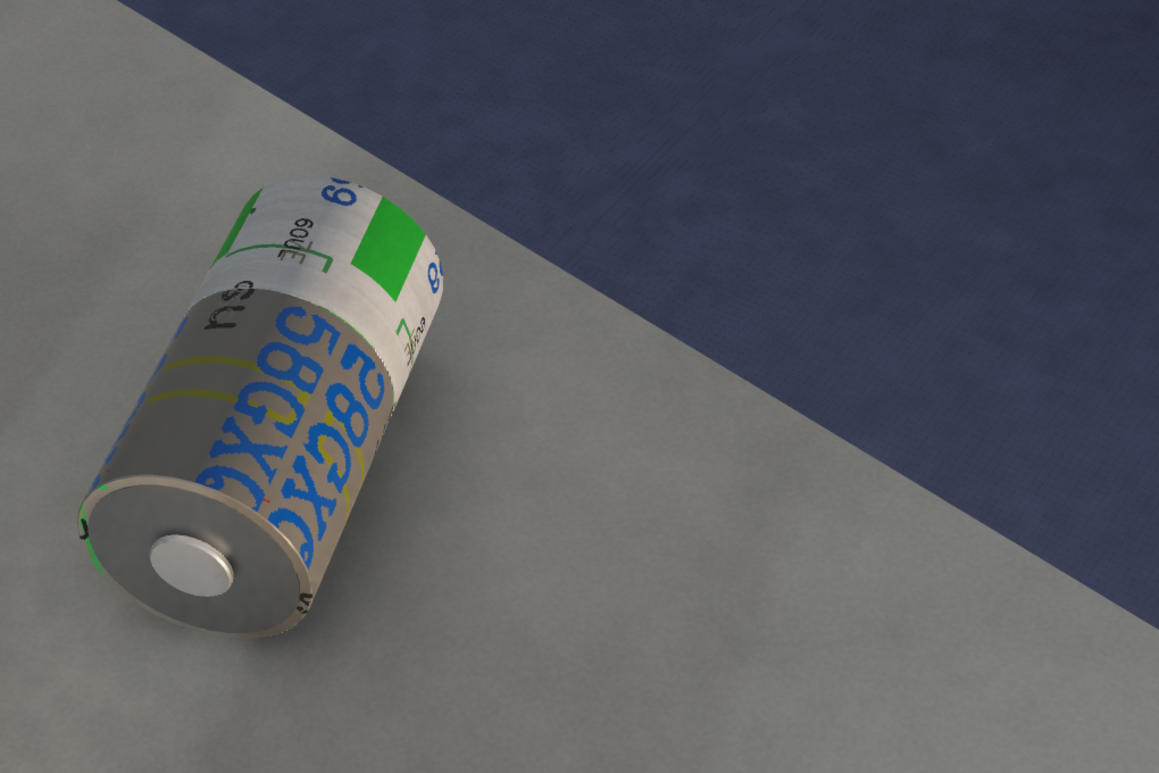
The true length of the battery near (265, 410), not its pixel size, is 7 cm.
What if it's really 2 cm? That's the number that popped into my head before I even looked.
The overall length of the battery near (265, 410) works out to 7 cm.
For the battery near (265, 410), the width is 3 cm.
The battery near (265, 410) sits 26 cm from the camera.
